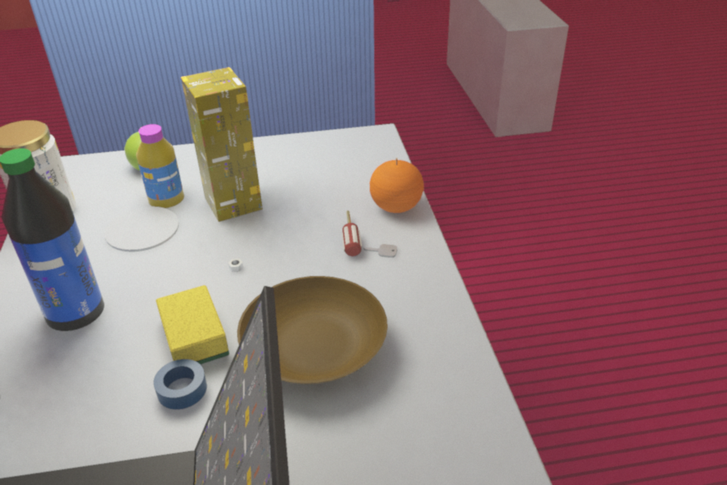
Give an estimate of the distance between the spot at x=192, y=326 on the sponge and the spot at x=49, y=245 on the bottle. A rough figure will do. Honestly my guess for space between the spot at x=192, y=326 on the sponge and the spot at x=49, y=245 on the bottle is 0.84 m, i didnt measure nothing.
It's about 0.17 m.
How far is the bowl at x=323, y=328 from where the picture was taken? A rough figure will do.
The camera is 0.77 m from the bowl at x=323, y=328.
